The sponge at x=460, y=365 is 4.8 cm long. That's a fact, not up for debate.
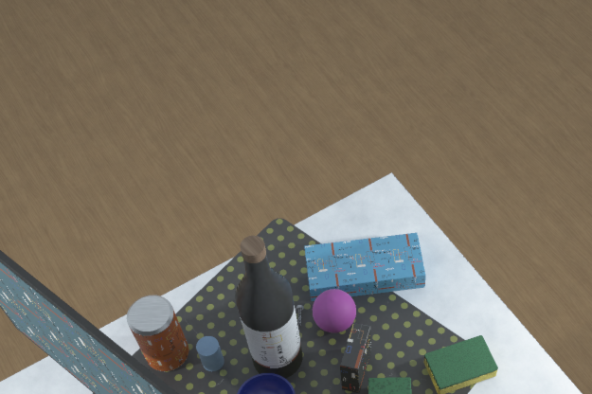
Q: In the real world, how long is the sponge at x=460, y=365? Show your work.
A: True size ≈ 4.8 cm (as stated)
There's nothing to calculate: the length is 4.8 cm.
